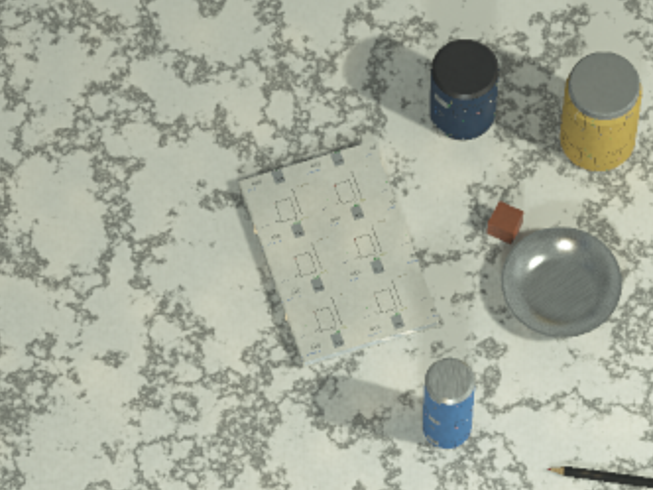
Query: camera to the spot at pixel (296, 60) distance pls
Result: ~4.82 m
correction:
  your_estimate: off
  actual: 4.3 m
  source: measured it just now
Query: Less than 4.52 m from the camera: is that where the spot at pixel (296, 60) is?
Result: yes
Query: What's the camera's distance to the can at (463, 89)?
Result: ~4.18 m
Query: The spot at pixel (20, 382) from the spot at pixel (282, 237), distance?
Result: ~0.29 m
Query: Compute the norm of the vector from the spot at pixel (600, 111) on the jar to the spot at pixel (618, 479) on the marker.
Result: ~0.35 m
